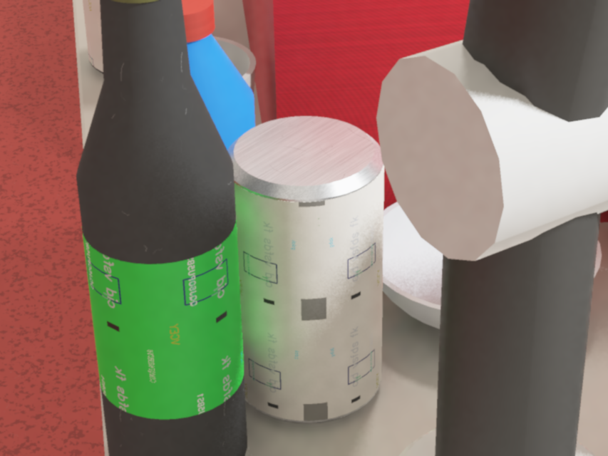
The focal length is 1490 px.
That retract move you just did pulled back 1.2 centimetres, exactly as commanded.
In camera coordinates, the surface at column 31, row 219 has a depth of 199.2 centimetres.
